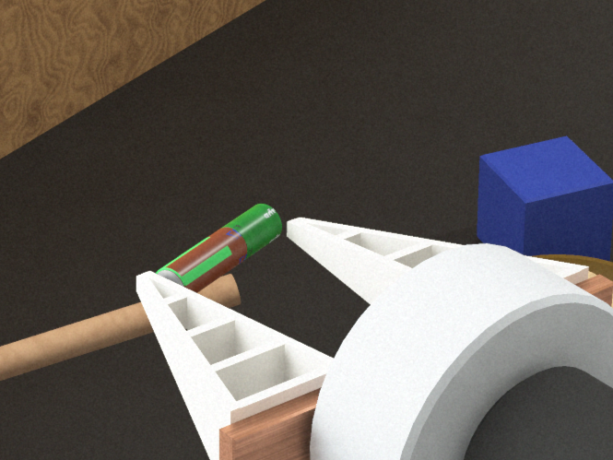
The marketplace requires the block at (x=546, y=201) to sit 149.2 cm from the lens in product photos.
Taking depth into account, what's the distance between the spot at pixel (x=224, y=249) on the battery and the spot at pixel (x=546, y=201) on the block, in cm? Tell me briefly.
~60.7 cm
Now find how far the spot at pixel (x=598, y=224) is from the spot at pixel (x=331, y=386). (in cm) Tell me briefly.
The distance is about 70.9 cm.
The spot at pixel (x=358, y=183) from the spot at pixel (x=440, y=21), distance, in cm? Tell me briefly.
My estimate is 18.7 cm.
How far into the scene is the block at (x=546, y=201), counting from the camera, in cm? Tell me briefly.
Around 129.9 cm.
